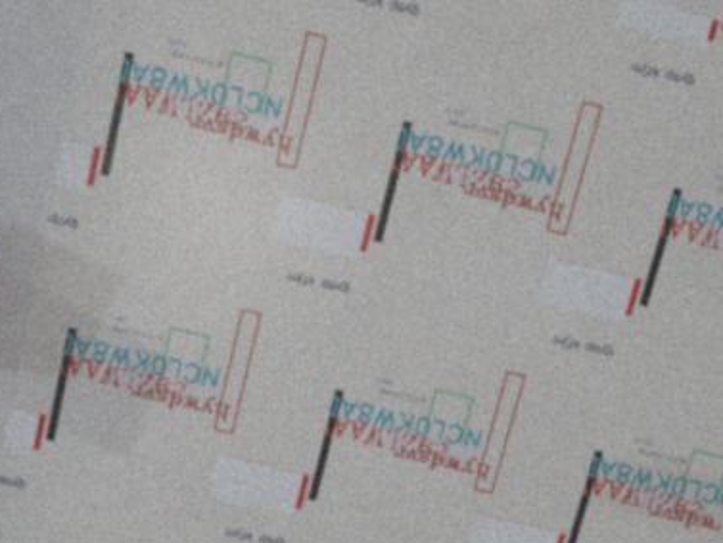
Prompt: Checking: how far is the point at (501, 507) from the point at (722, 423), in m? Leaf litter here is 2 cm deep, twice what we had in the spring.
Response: Somewhere around 0.068 metres.

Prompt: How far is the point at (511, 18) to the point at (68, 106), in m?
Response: It's about 0.123 metres.

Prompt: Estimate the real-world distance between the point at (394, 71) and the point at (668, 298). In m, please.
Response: It's about 0.101 metres.

